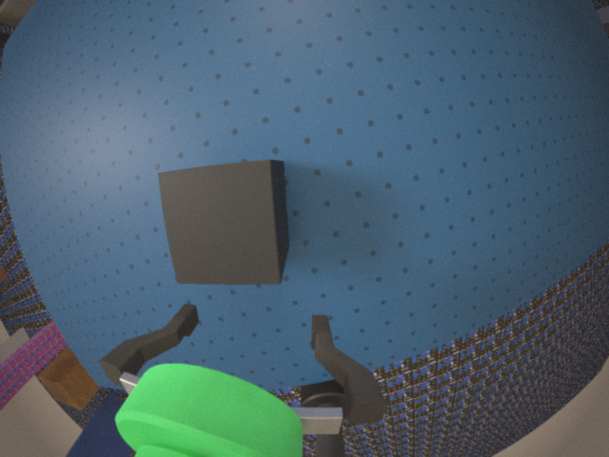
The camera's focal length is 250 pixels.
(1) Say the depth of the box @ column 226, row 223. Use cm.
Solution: It's roughly 17.2 cm from the lens.
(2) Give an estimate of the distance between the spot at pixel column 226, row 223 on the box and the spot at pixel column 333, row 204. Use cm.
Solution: Close to 12.6 cm.
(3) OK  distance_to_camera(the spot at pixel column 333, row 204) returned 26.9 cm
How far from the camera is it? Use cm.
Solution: 26.9 cm.
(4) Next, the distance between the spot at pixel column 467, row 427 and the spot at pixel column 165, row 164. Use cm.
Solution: Straight line: 283.3 cm.
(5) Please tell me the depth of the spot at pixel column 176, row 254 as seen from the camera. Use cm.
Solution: 18.5 cm from the camera.
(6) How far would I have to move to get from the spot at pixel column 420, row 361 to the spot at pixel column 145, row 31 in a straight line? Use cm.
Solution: 162.7 cm
